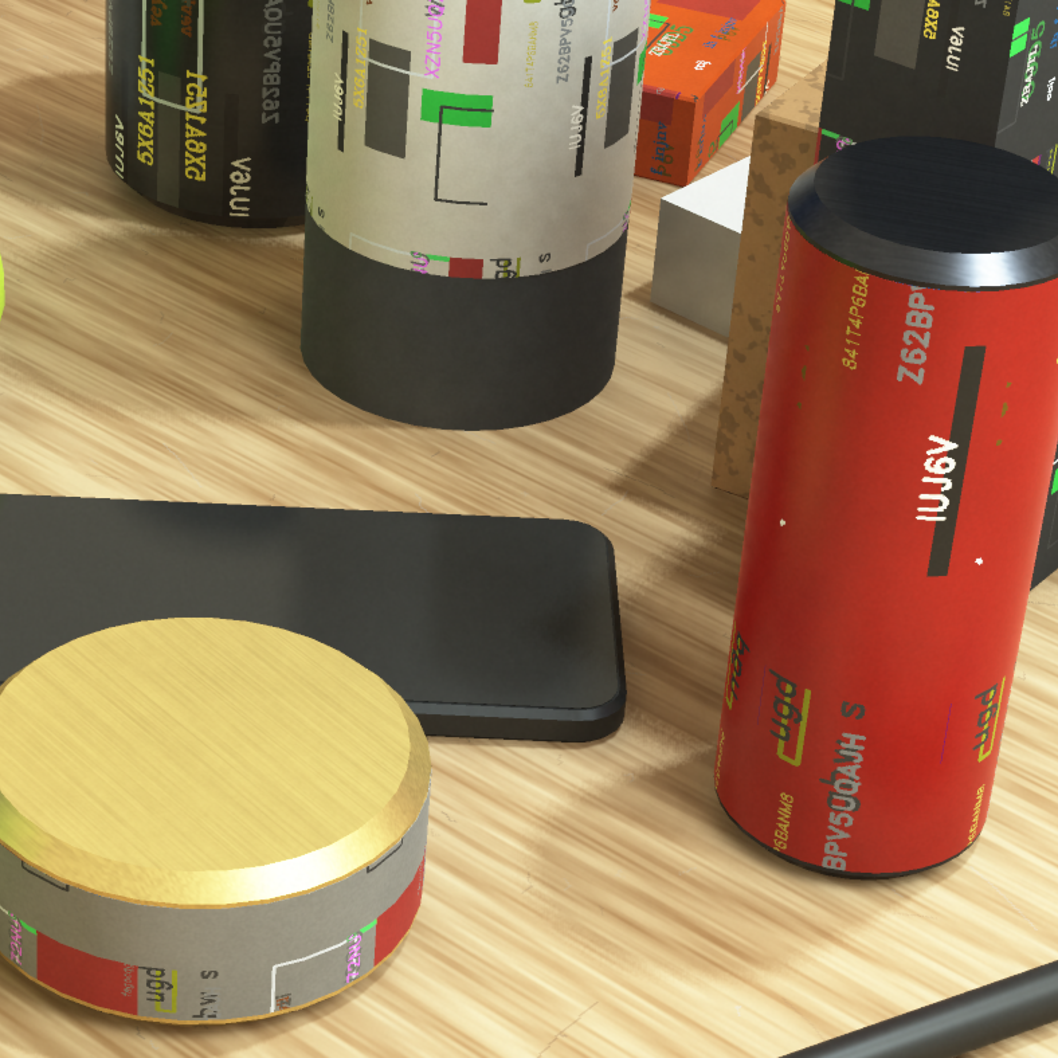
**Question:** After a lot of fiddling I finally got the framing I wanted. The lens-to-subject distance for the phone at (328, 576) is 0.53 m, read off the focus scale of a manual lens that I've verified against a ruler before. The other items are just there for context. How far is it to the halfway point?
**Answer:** 0.265 m

